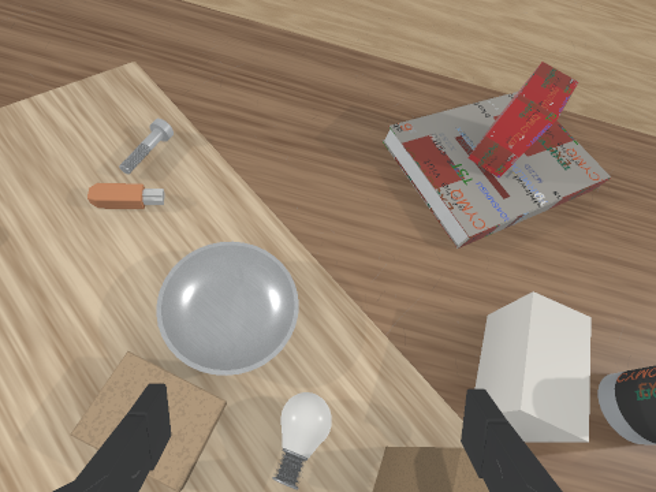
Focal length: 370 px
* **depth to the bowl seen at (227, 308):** 27 cm
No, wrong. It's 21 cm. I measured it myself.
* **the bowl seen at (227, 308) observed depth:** 21 cm
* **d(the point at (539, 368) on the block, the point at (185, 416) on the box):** 17 cm
